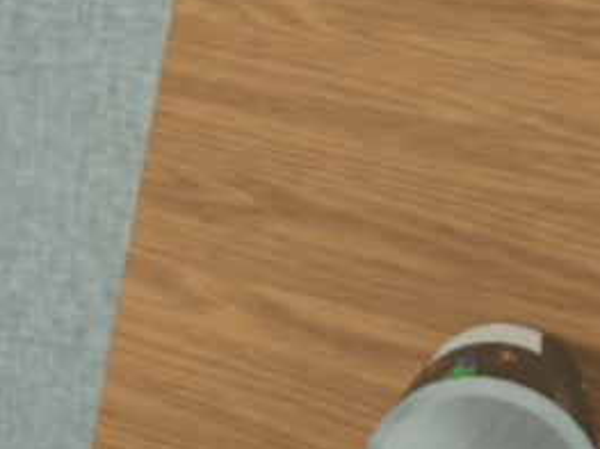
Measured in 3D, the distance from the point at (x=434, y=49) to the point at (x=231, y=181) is 10 cm.
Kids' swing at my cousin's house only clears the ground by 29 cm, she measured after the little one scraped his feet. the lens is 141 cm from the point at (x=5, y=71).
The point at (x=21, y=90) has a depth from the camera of 140 cm.
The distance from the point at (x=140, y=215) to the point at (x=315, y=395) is 13 cm.
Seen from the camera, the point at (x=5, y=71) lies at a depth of 141 cm.
